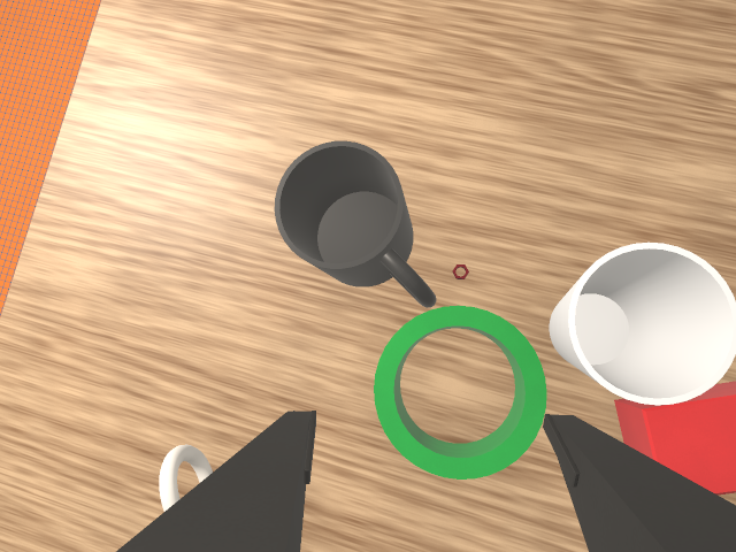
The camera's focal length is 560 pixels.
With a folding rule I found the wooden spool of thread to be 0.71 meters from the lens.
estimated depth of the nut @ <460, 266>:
0.38 meters
